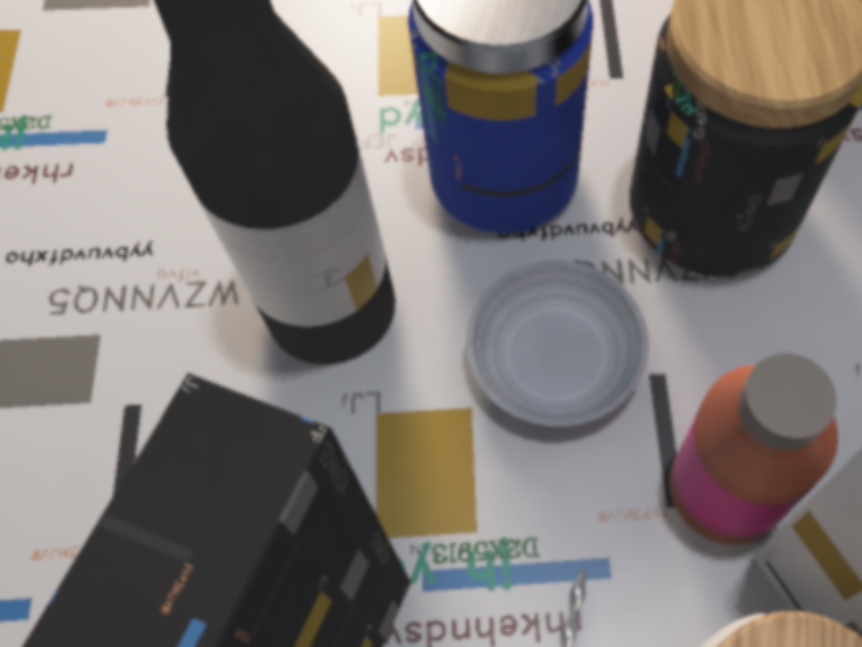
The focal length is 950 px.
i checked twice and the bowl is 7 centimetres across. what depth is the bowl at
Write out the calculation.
Actual size = 7.0 cm (your figure)
Endpoints: (466, 343), (647, 343)
Apparent size = 647 − 466 = 181 px
Depth = focal length × actual size / apparent size = 950 × 7.0 / 181 = 36.7 cm
